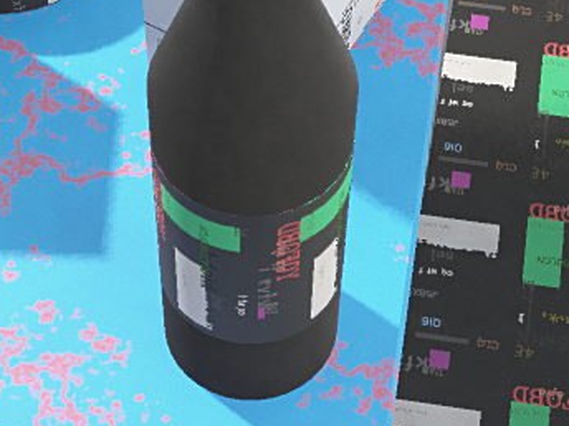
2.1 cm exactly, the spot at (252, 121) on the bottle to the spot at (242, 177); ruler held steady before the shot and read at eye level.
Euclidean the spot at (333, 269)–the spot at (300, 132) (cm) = 9.2
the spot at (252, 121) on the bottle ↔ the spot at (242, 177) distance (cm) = 2.1
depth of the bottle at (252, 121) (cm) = 50.3
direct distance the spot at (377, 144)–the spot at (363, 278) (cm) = 6.2
